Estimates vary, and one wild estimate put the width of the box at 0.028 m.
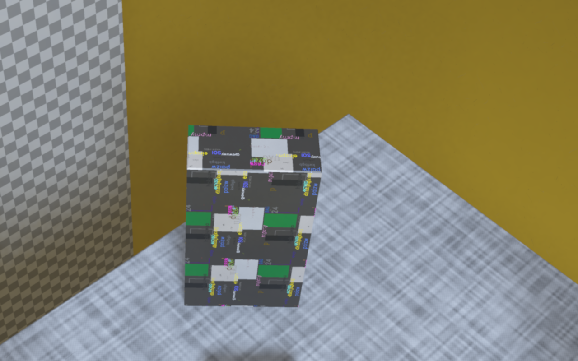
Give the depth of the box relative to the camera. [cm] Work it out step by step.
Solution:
Real span ≈ 8.8 cm
Endpoints: (186, 215), (313, 218)
Span in pixels = √((313 − 186)² + (218 − 215)²) = 127 px
Focal length ≈ 960 px
Depth = focal length × real span / span in pixels = 960 × 8.8 / 127 = 66.5 cm
